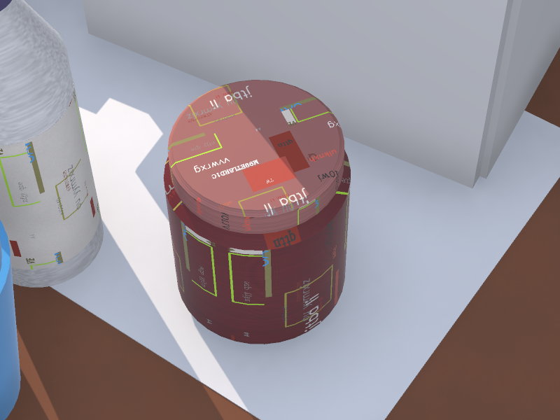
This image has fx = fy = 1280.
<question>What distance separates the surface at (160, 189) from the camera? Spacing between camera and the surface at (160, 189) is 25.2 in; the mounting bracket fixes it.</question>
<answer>25.2 in</answer>
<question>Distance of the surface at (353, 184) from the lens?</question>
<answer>25.2 in</answer>
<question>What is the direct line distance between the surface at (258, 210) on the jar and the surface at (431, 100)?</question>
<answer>5.4 in</answer>
